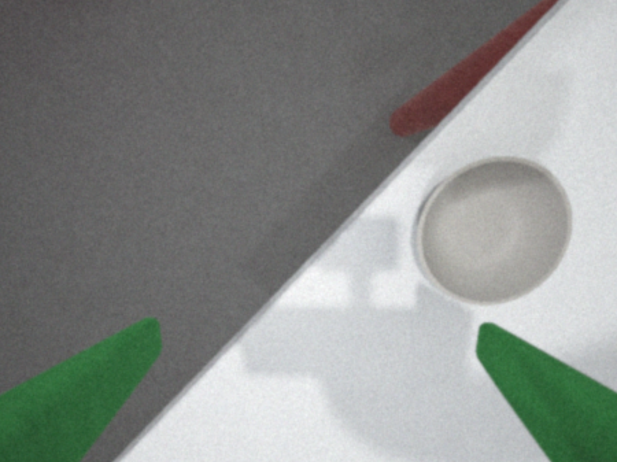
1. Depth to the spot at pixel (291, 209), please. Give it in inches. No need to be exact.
41 inches
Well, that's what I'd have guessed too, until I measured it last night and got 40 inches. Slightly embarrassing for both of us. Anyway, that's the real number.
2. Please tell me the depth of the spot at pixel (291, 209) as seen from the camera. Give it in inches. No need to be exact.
40 inches
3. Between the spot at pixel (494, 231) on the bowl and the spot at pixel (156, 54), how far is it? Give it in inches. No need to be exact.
42 inches
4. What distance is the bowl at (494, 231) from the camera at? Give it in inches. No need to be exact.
8 inches
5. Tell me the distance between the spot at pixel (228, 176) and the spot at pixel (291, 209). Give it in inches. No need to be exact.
9 inches
